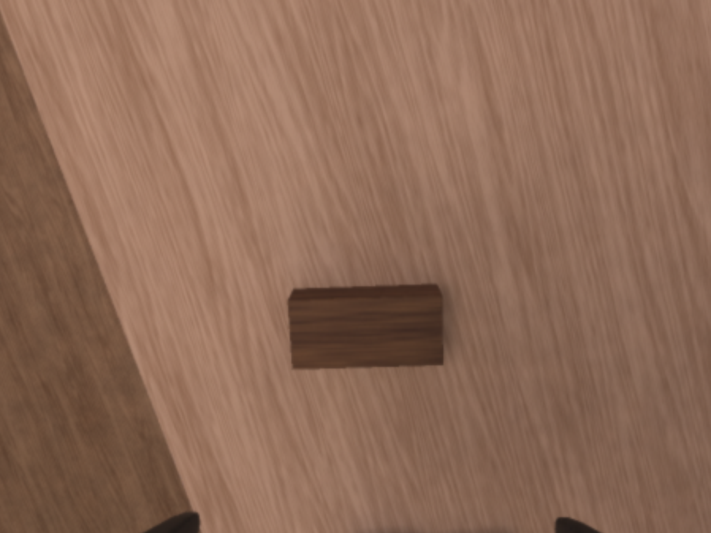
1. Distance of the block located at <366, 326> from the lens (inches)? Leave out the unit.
14.7
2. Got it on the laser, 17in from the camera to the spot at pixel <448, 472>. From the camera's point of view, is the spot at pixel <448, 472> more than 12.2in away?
Yes.
